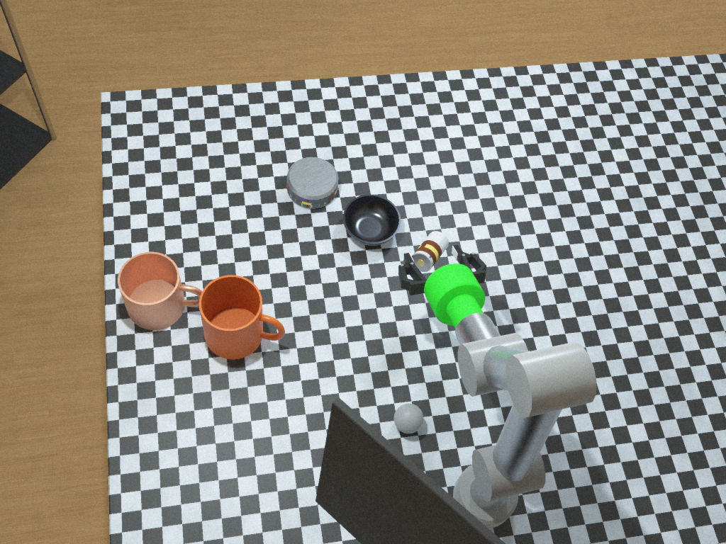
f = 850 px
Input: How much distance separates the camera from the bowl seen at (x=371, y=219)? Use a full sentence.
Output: The bowl seen at (x=371, y=219) sits 55 inches from the camera.
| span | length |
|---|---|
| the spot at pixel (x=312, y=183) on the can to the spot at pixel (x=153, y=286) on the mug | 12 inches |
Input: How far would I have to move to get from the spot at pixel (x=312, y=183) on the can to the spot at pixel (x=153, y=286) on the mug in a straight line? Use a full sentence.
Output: The direct distance between the spot at pixel (x=312, y=183) on the can and the spot at pixel (x=153, y=286) on the mug works out to 12 inches.
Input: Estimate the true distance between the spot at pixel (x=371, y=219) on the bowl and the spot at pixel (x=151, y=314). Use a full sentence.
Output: Taking depth into account, the spot at pixel (x=371, y=219) on the bowl and the spot at pixel (x=151, y=314) are 15.5 inches apart.
